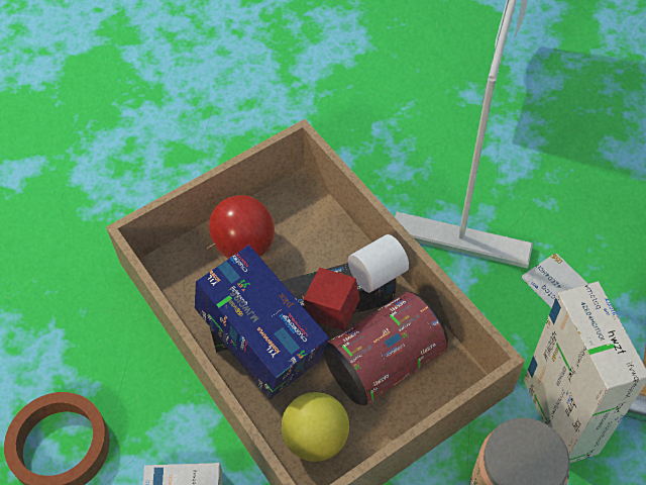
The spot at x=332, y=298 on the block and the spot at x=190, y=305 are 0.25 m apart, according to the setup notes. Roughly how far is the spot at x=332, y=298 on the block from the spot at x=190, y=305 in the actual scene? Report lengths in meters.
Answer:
0.25
